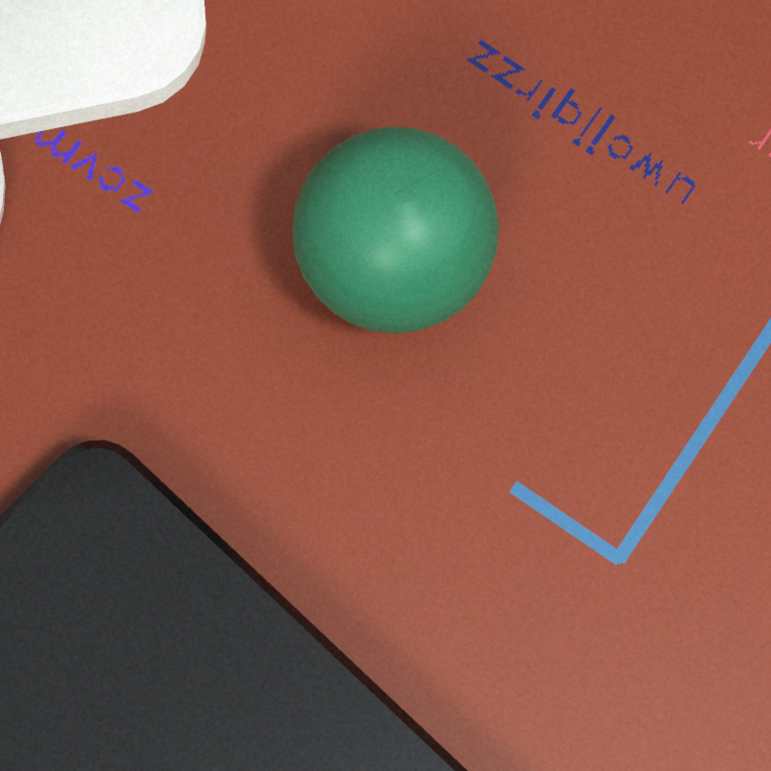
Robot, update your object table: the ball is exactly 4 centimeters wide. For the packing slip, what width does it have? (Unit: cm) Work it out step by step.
True size ≈ 4.0 cm (as stated)
No estimate is needed, so the answer is 4.0 cm.
